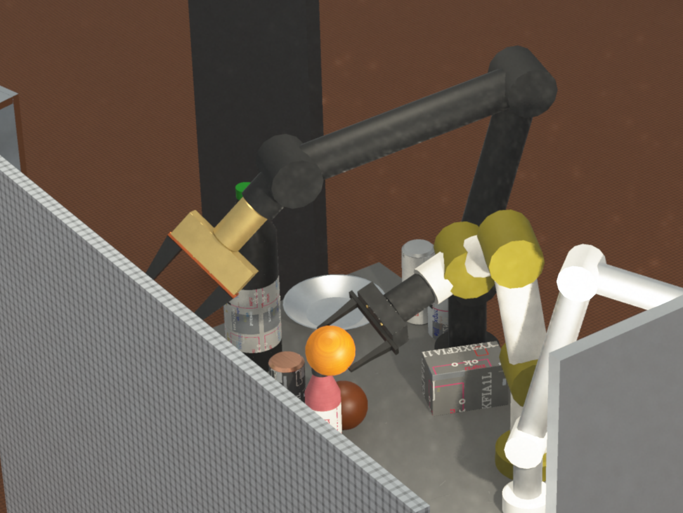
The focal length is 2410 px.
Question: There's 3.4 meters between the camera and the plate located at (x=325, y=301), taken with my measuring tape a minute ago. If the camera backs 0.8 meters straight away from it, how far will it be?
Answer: 4.2 meters.

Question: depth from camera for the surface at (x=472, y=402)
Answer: 3.16 meters.

